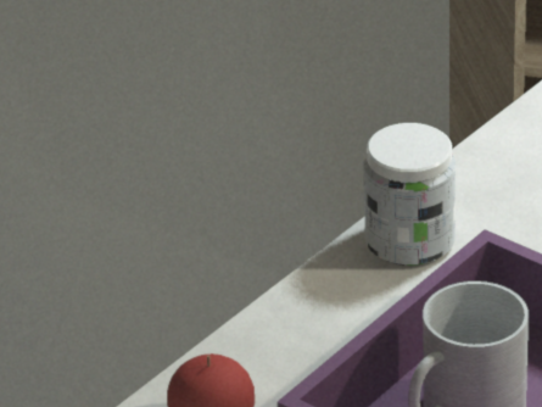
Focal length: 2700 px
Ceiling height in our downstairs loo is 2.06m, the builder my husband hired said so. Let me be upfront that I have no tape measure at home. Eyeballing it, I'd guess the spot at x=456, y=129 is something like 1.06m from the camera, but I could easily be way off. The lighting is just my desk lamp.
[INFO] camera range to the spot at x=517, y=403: 2.32m
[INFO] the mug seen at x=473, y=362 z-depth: 2.27m
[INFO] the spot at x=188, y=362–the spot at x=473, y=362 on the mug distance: 0.25m
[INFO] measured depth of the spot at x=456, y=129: 3.91m
